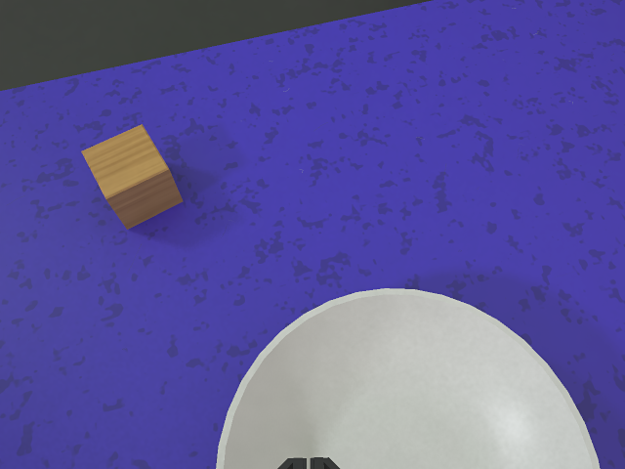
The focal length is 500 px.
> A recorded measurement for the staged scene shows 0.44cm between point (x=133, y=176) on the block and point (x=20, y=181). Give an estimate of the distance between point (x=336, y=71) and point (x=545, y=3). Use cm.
Somewhere around 17.5cm.
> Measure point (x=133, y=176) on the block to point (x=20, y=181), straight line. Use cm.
That 0.44cm doesn't fit this picture. I'd estimate 9.1cm.
